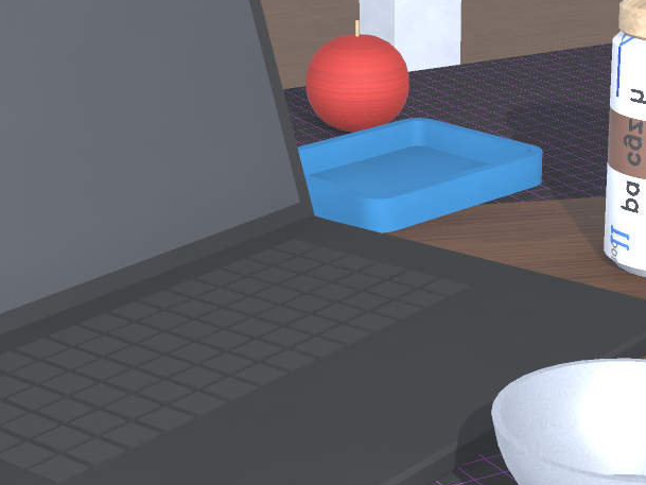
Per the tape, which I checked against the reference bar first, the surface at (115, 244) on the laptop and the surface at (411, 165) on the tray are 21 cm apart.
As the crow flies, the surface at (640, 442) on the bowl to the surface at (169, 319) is 18 cm.
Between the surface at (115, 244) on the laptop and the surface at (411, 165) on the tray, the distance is 21 cm.
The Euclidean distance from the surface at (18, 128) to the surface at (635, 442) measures 24 cm.
